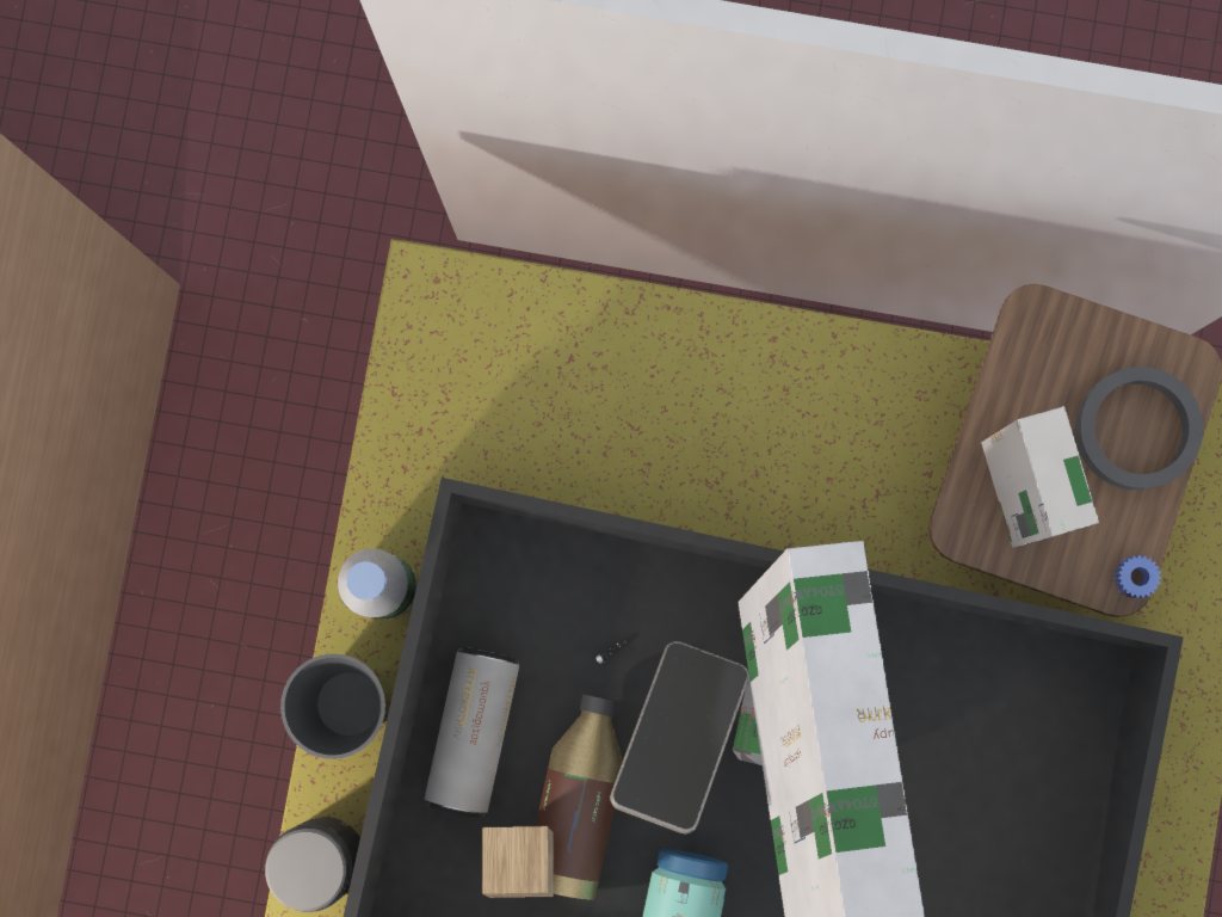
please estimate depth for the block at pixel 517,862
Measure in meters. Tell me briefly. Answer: Approximately 1.77 metres.
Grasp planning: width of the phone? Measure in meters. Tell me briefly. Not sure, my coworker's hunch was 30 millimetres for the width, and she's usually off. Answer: The phone: about 0.07 metres.
